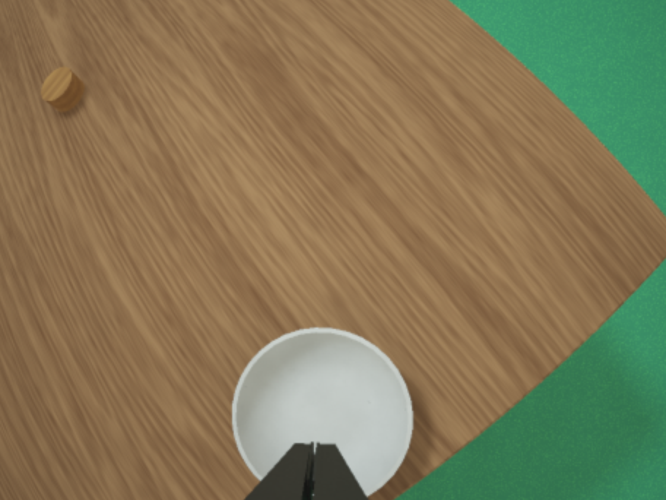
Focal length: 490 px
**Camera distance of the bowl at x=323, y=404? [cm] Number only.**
33.6

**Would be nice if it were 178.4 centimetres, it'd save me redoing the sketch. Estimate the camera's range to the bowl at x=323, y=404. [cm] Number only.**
33.6

